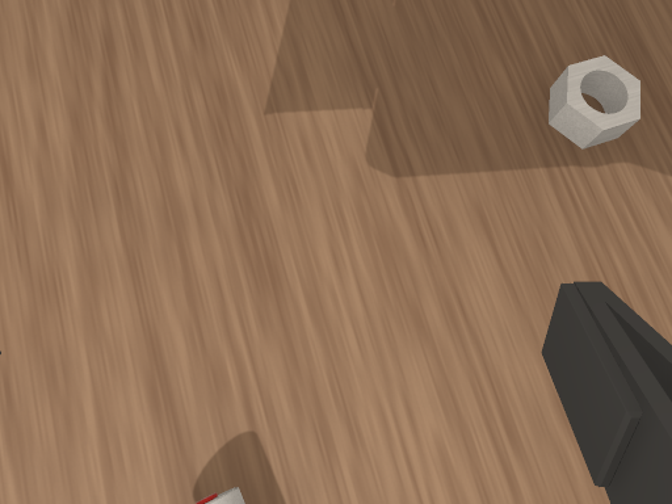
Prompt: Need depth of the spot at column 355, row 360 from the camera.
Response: 215 millimetres

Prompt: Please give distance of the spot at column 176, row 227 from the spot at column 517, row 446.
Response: 151 millimetres

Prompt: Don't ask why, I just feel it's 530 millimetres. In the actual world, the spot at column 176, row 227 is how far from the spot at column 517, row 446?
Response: 151 millimetres

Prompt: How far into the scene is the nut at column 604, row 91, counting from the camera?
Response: 257 millimetres

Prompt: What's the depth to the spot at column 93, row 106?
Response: 234 millimetres

